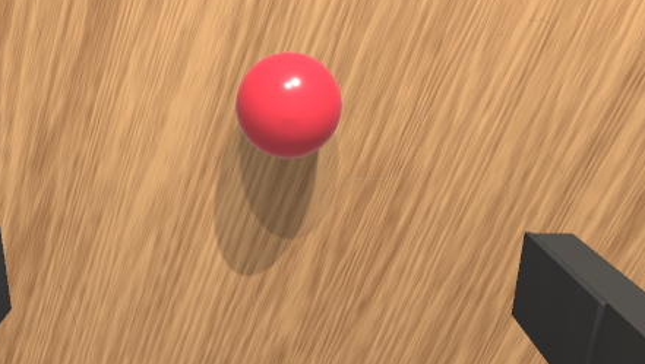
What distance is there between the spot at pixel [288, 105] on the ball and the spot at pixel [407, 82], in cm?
around 6.3 centimetres
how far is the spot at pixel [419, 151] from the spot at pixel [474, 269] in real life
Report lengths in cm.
around 6.2 centimetres
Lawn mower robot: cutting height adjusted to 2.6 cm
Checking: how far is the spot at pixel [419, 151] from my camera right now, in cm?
around 24.6 centimetres
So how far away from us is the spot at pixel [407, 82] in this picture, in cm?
around 23.7 centimetres
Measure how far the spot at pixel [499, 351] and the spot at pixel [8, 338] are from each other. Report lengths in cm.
around 22.9 centimetres
